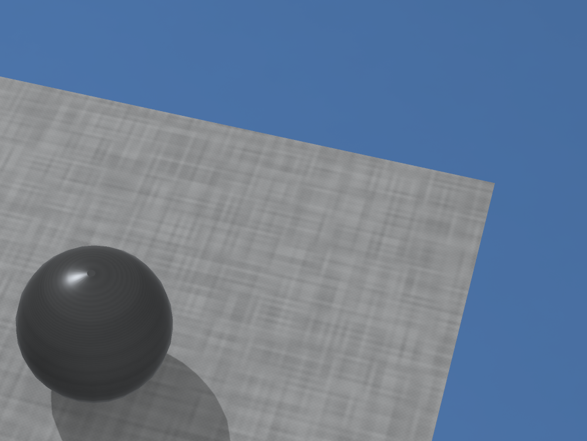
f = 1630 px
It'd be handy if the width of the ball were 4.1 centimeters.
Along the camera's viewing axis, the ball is 39.4 centimeters out.
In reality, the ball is 3.9 centimeters wide.
